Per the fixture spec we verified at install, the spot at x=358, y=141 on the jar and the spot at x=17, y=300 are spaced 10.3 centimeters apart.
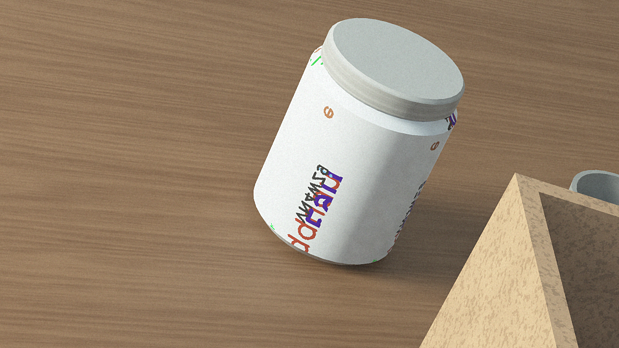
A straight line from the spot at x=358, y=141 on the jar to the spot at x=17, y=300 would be 10.3 centimeters long.
